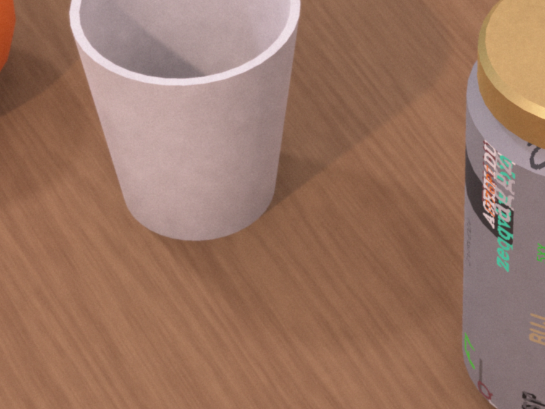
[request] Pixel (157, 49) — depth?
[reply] 34.7 inches
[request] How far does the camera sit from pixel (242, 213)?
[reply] 34.3 inches
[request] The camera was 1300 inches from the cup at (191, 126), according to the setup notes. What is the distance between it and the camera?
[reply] About 32.6 inches, going by the photo. Is 1300 inches a typo?
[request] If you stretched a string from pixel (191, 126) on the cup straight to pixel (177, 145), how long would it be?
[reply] 0.4 inches
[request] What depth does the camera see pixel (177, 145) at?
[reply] 32.9 inches
